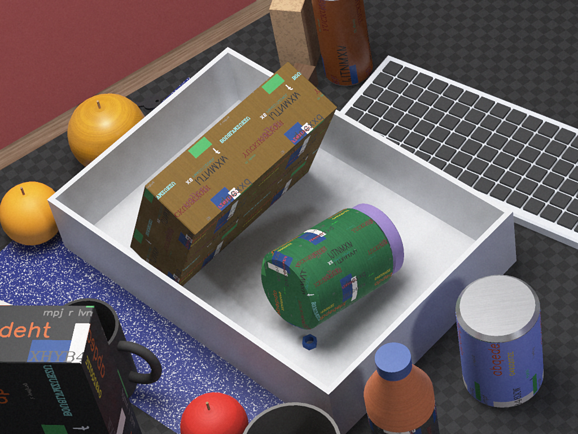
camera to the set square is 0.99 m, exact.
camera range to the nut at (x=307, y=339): 1.67 m
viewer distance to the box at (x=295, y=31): 1.86 m
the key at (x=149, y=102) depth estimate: 1.91 m
